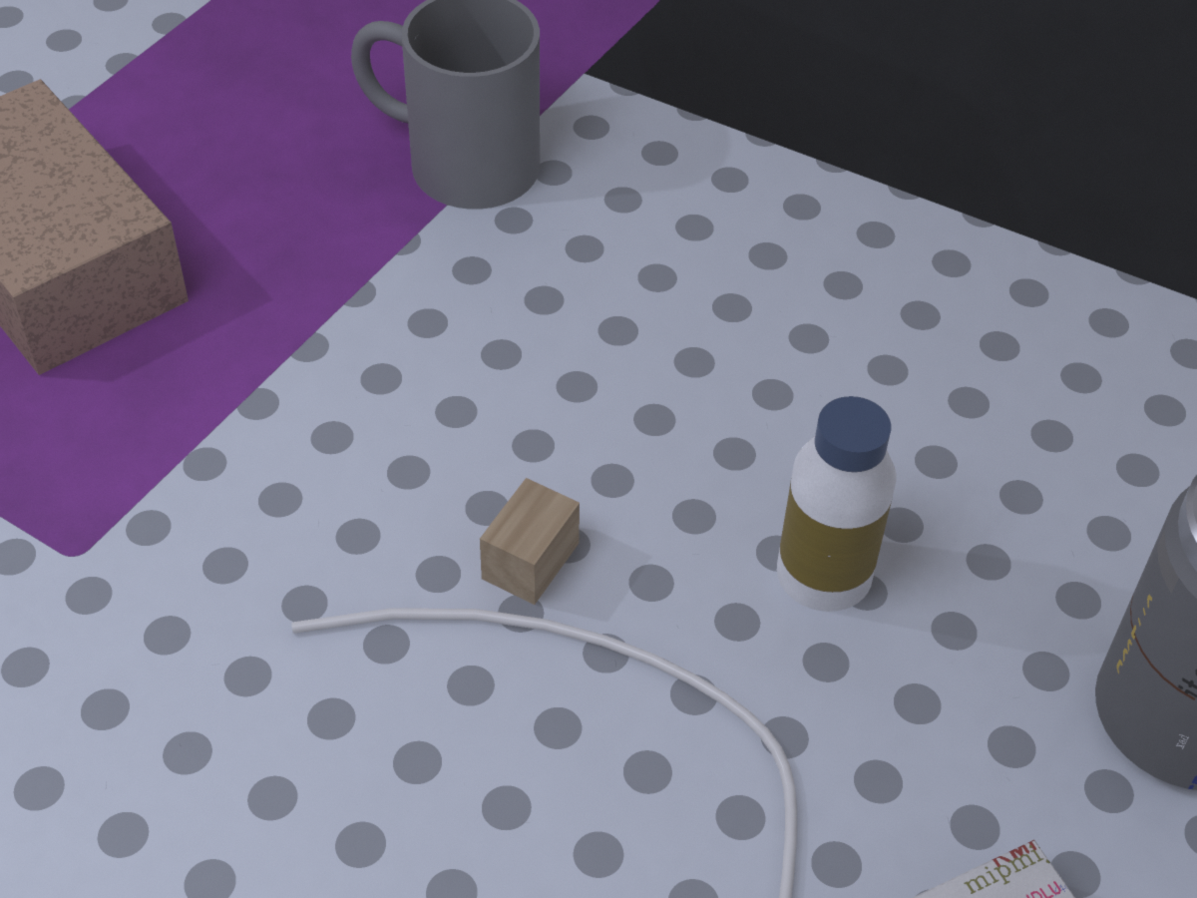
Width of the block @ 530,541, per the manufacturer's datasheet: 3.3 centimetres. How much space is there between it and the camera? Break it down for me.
Real size ≈ 3.3 cm (your figure)
Opposite edges: (496, 516), (563, 564)
Apparent size = √((563 - 496)² + (564 - 516)²) = 82 px
Focal length ≈ 1820 px
Distance from the camera = focal length × real size / apparent size = 1820 × 3.3 / 82 = 73.2 cm
